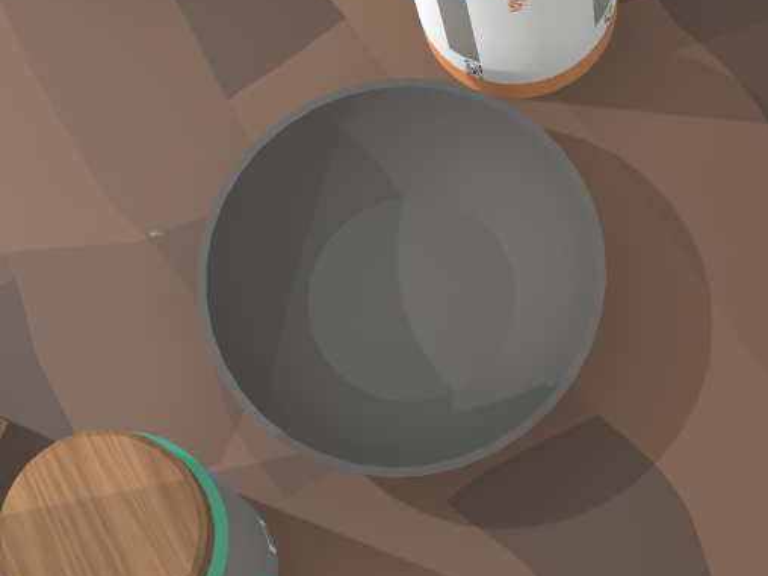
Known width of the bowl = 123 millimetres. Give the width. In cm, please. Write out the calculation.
Real size = 12.3 cm (from the question)
Answer: 12.3 cm
